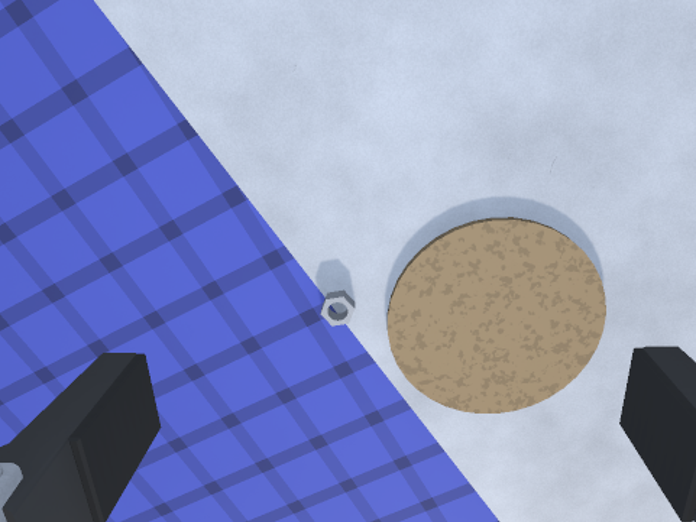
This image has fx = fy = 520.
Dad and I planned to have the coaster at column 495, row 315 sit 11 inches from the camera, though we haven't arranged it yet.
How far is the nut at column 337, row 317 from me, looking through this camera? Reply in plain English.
Roughly 8.9 inches.
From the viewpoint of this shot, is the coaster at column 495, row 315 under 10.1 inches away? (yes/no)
yes
